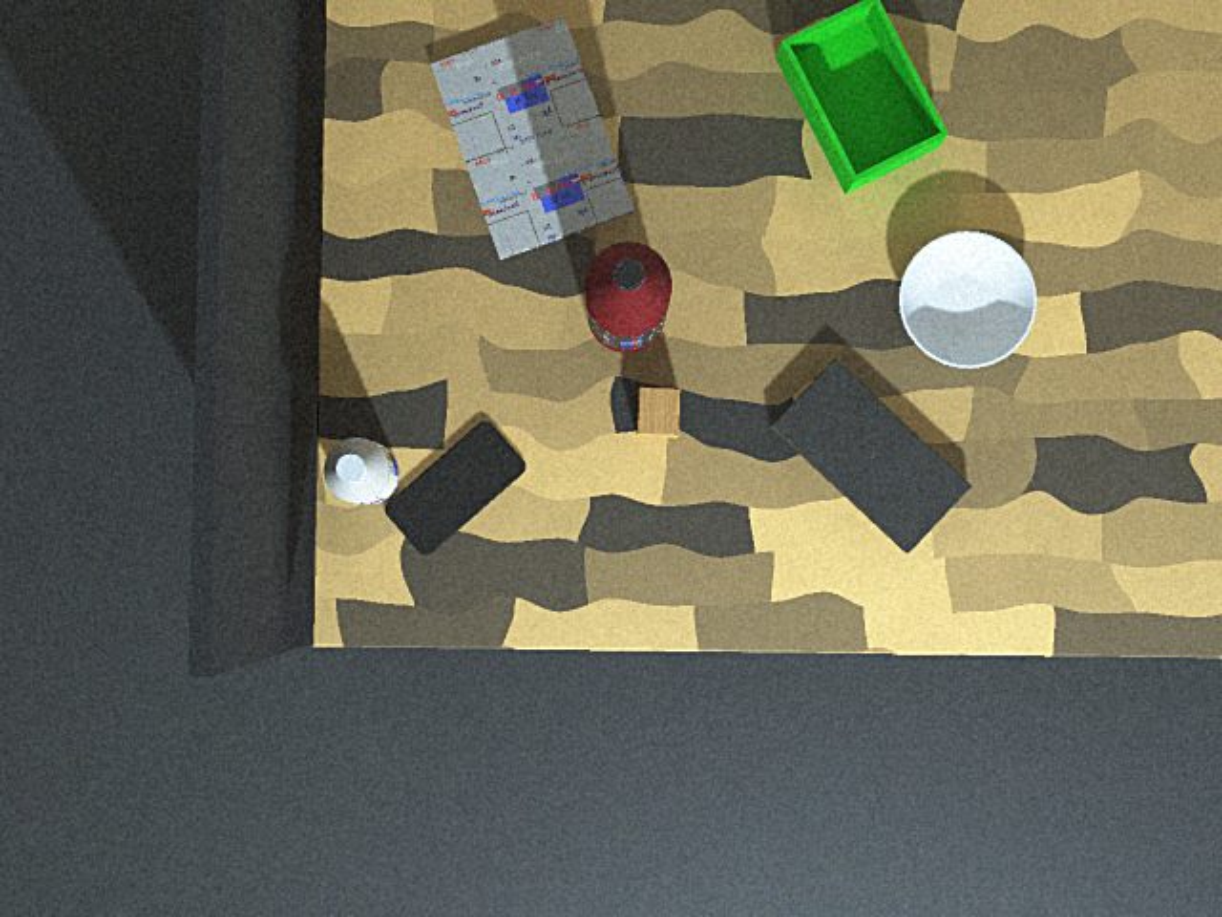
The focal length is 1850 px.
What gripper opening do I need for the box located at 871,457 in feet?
0.3 feet

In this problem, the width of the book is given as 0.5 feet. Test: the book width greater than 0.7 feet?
No

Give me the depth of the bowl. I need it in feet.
6.6 feet

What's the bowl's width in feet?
0.5 feet

